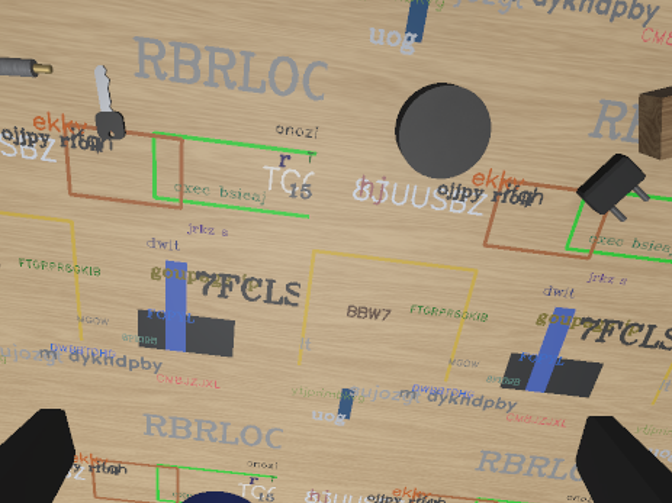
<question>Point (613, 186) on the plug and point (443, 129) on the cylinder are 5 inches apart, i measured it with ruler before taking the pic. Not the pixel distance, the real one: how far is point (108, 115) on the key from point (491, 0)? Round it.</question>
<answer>about 10 inches</answer>
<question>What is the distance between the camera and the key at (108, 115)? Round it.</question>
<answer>about 14 inches</answer>
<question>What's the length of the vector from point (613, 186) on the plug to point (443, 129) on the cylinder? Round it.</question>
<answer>5 inches</answer>
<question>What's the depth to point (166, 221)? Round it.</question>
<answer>about 15 inches</answer>
